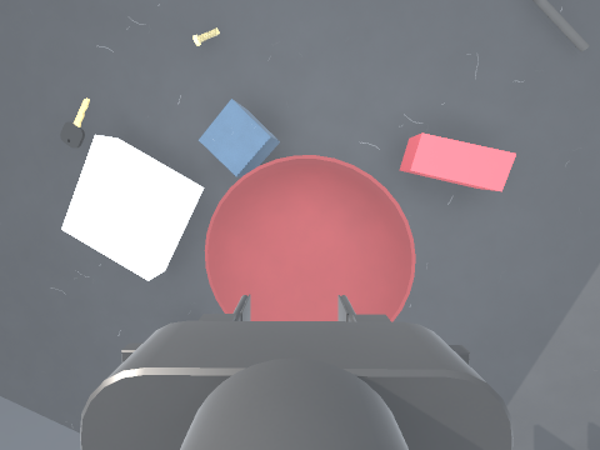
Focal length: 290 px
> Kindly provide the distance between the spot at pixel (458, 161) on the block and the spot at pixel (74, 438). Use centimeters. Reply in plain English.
Estimated: 73.8 cm.
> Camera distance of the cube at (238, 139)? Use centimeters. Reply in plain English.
The cube at (238, 139) sits about 26.4 cm away.
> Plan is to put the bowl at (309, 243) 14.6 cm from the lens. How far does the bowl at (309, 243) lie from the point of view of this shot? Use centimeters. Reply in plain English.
The depth is 32.1 cm.
